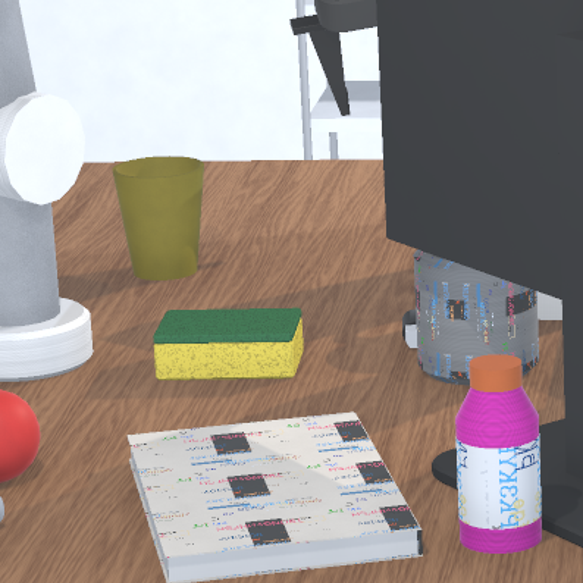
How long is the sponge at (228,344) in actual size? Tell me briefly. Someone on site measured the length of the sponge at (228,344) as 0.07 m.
It's 0.07 m, as stated.

